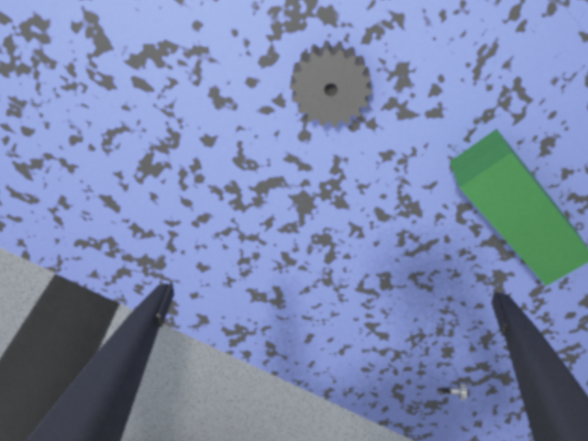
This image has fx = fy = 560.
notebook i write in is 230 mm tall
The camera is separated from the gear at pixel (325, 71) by 308 mm.
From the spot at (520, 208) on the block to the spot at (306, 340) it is 204 mm.
